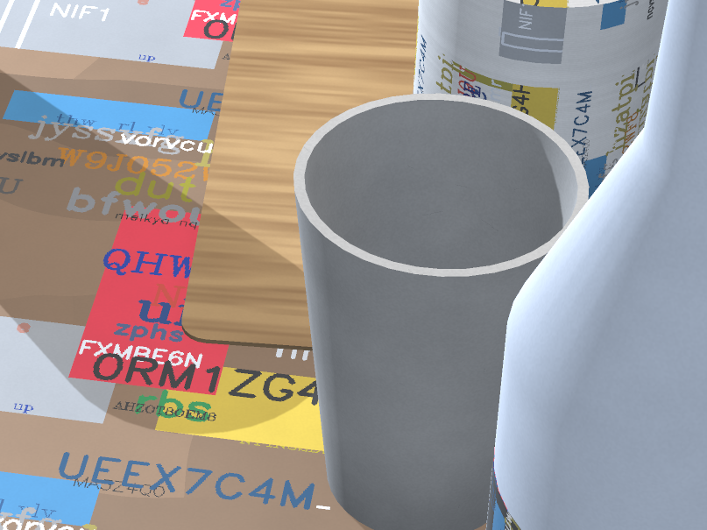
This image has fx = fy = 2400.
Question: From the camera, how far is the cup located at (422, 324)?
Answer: About 63.4 cm.

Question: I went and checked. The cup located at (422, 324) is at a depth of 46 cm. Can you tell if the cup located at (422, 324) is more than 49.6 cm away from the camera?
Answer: No.

